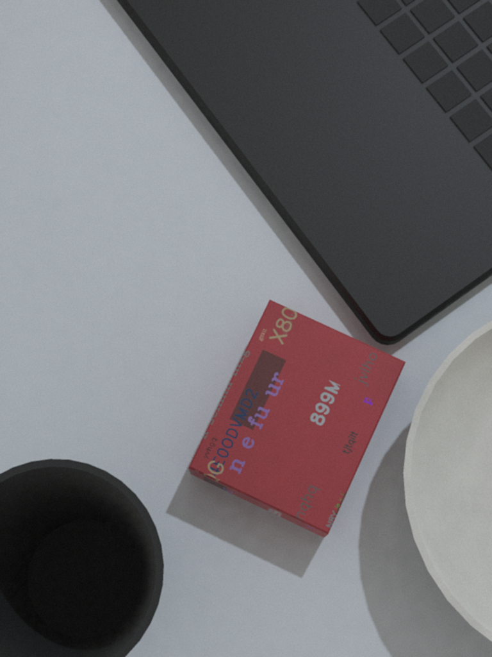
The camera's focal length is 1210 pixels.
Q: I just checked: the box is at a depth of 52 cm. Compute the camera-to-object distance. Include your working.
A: Distance from the camera ≈ 52.0 cm (your figure)
There's nothing to calculate: the depth is 52.0 cm.
